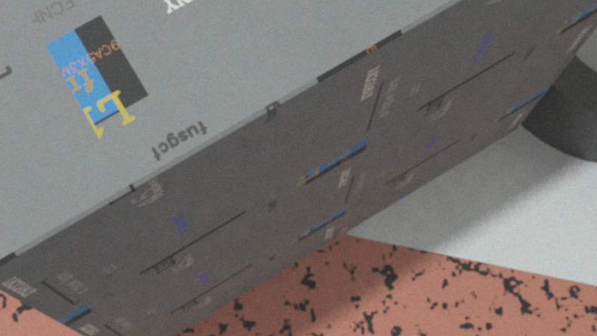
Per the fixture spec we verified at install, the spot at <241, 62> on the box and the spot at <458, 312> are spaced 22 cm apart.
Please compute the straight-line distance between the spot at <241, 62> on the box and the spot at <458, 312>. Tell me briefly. 22 cm
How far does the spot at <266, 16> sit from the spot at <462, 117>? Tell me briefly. Straight line: 13.1 cm.
